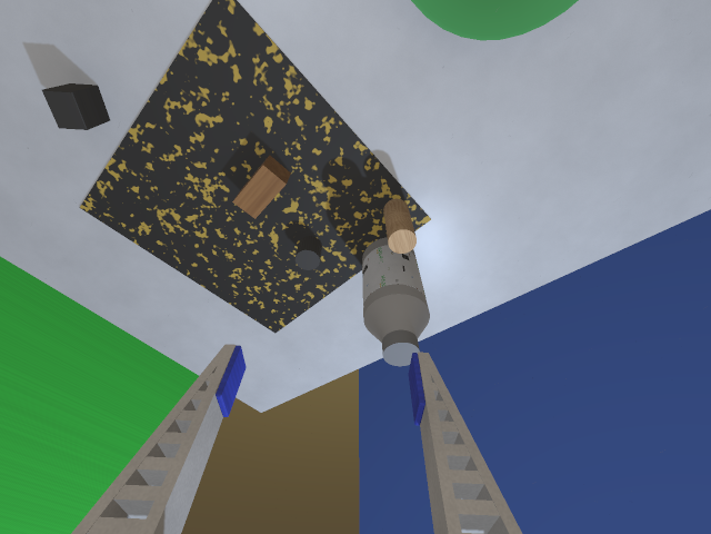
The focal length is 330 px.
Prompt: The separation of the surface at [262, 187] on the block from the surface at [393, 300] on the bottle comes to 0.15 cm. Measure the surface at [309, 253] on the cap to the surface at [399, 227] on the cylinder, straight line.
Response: approximately 0.1 m

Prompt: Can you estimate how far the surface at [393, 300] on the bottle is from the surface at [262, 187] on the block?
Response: Roughly 0.153 m. The 0.15 cm figure must have the wrong number or unit.

